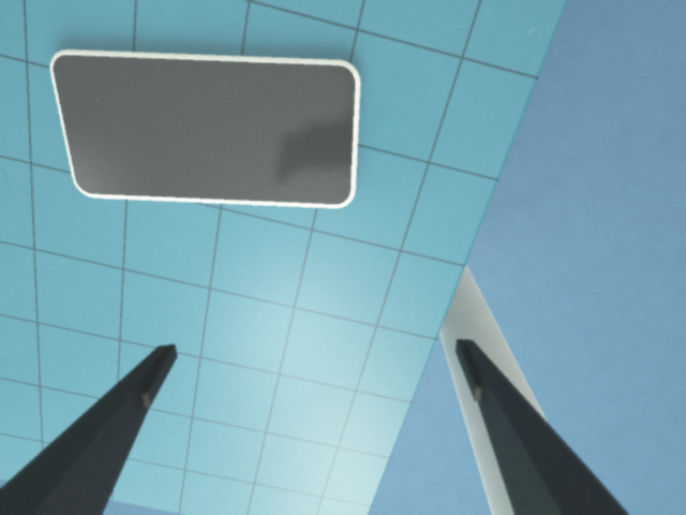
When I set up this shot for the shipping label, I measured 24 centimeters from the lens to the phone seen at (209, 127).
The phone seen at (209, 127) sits 24 centimeters from the camera.
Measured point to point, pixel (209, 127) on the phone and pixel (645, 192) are 116 centimeters apart.
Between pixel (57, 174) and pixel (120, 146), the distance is 5 centimeters.
